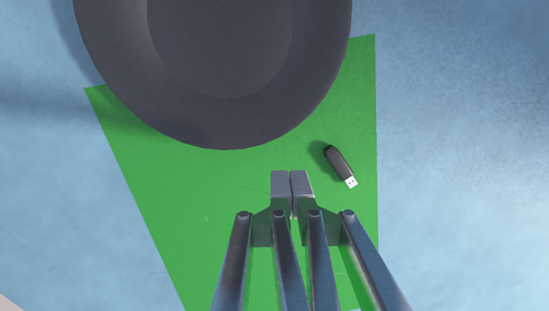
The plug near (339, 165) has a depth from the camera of 20 cm.
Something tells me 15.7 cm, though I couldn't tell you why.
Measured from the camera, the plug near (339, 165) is 20 cm away.
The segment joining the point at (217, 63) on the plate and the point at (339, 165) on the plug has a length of 12.8 cm.
